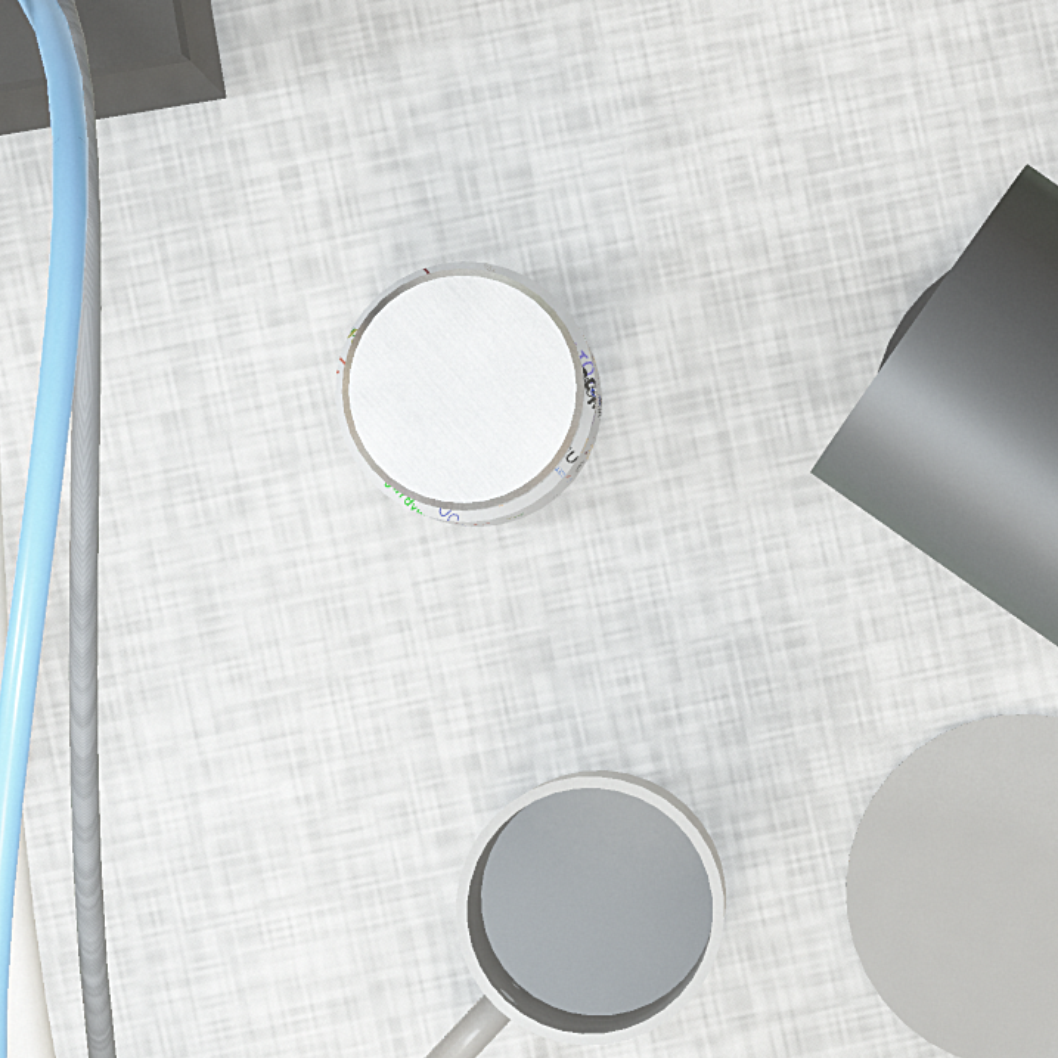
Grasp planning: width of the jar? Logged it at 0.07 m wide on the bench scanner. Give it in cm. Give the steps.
Physical size ~ 7.0 cm (as stated)
Answer: 7.0 cm
